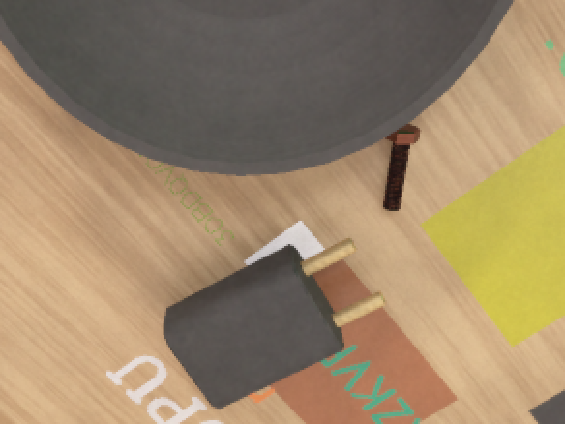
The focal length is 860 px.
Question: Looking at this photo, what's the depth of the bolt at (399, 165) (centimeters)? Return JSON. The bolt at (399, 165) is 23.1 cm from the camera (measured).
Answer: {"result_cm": 23.1}

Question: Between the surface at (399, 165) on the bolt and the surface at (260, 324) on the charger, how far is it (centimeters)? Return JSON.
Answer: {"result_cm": 5.6}

